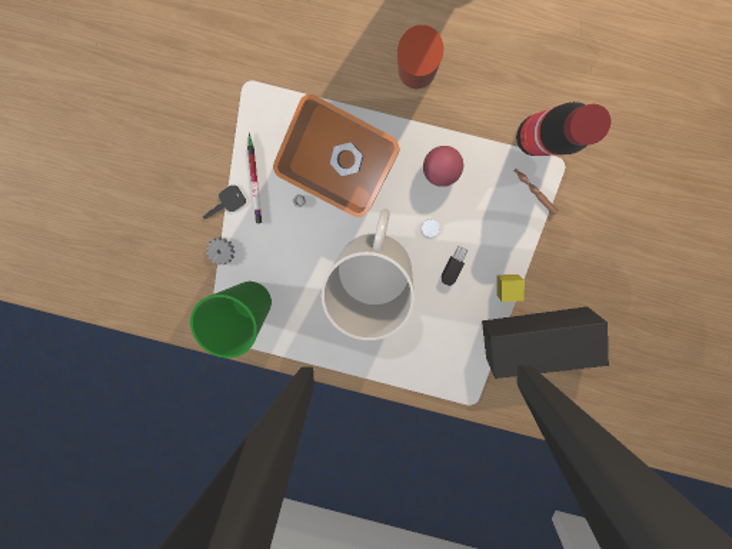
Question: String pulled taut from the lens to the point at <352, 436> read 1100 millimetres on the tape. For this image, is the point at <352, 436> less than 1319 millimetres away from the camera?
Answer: yep

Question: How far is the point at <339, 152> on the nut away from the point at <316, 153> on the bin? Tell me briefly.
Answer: It comes to 25 millimetres.

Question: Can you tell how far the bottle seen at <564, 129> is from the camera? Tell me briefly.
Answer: The camera is 240 millimetres from the bottle seen at <564, 129>.

